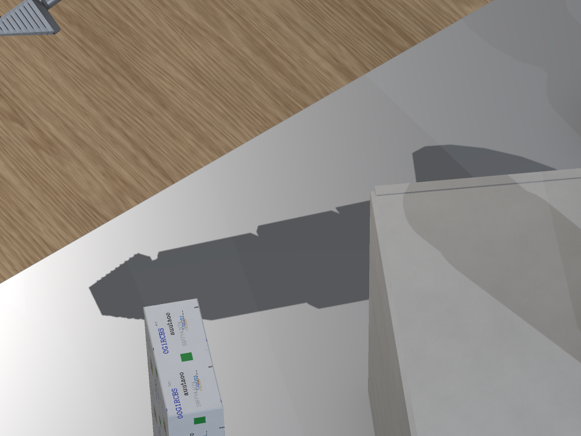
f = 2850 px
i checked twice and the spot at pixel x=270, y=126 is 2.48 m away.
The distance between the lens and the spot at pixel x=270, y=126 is 2.48 m.
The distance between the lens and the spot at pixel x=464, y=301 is 1.44 m.
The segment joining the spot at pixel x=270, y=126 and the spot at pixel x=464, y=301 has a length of 1.05 m.
